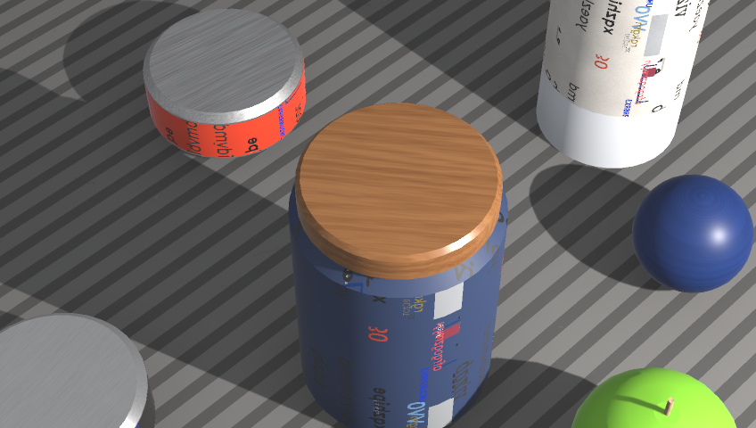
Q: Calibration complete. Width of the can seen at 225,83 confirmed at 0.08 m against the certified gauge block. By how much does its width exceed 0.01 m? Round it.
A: 0.07 m
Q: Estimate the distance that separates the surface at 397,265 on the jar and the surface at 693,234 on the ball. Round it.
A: 0.17 m
